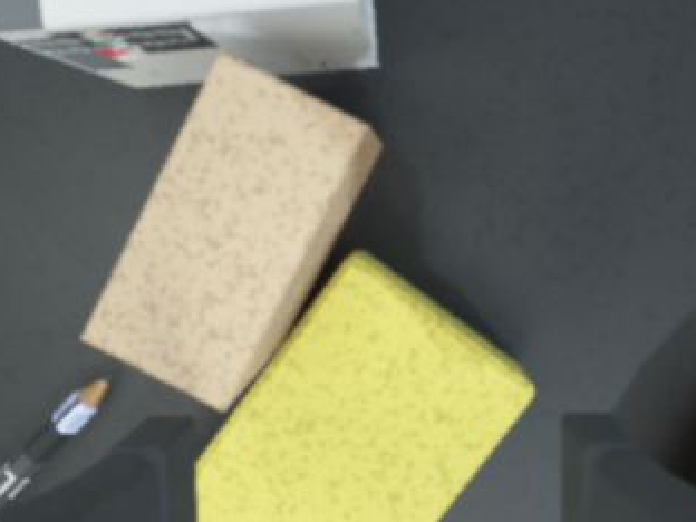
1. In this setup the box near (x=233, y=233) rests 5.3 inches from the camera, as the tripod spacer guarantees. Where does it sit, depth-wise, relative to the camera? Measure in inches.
5.3 inches
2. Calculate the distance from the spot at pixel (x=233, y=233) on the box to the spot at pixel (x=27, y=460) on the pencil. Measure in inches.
about 4.6 inches
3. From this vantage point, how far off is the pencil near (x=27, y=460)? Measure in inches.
about 8 inches
